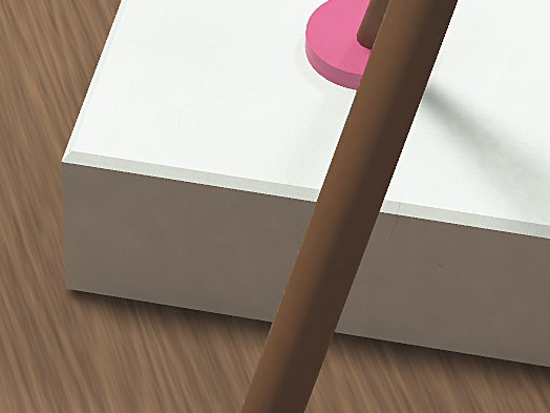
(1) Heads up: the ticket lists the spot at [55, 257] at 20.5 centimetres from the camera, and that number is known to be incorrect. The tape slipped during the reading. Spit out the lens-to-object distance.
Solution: 70.5 centimetres
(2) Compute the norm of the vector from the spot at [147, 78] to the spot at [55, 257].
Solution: 5.2 centimetres
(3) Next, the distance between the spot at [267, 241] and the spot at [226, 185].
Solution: 1.8 centimetres
